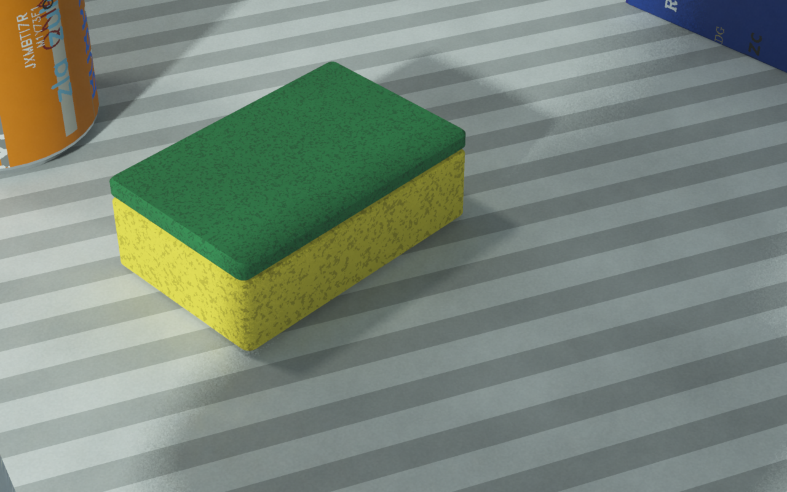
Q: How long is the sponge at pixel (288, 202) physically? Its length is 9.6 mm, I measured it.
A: That 9.6 mm doesn't fit this picture. I'd estimate 9.6 centimeters.
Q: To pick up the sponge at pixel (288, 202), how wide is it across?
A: 6.4 centimeters
